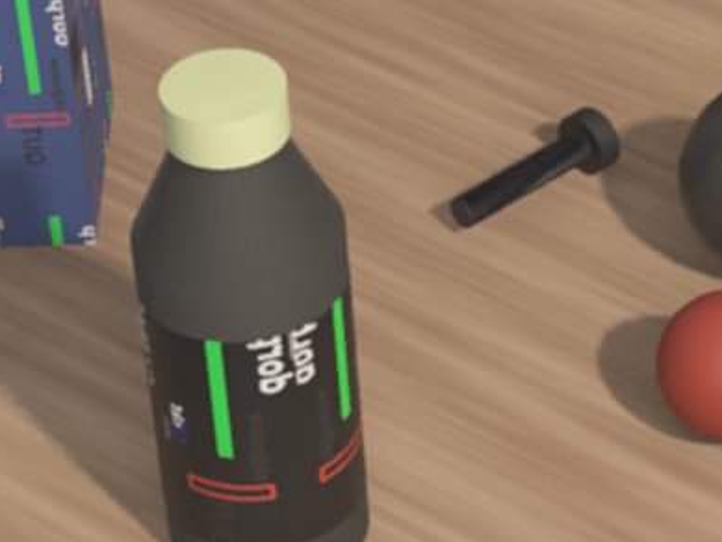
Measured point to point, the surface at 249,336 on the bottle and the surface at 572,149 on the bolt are 198 mm apart.
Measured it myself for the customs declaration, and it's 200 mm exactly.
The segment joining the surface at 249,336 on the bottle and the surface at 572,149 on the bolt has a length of 200 mm.
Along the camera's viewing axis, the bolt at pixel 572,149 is 964 mm out.
